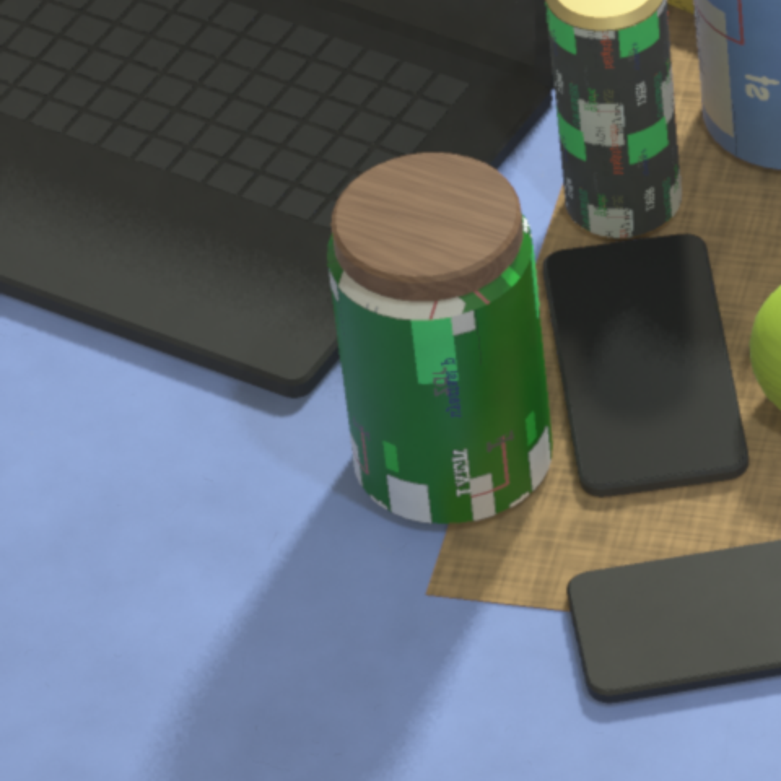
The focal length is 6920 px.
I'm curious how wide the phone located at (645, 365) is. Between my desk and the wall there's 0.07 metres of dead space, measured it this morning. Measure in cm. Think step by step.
Depth ≈ 305.5 cm
Edge pixels: (561, 379), (726, 350)
Size in pixels = sqrt((726 - 561)^2 + (379 - 350)^2) = 168 px
Physical size = depth * size in pixels / focal length = 305.5 * 168 / 6920 = 7.4 cm
